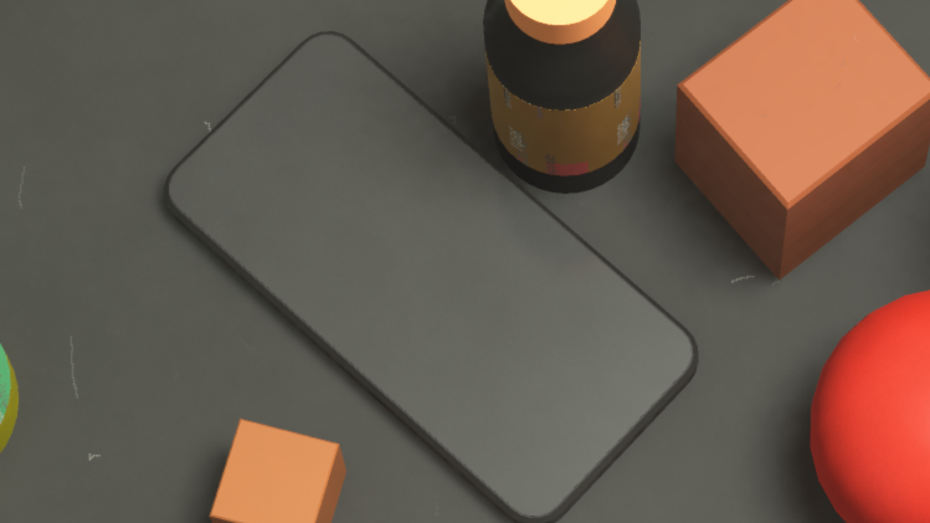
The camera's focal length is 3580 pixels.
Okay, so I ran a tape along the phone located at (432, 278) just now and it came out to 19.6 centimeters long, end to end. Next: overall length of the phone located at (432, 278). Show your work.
Actual size ≈ 19.6 cm, as given
Answer: 19.6 cm
